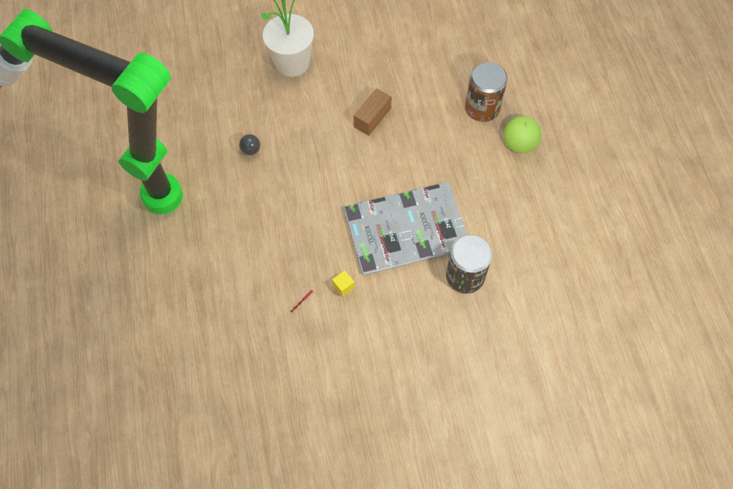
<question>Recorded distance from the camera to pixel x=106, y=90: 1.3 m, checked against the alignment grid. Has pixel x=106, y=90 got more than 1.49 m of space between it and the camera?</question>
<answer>no</answer>
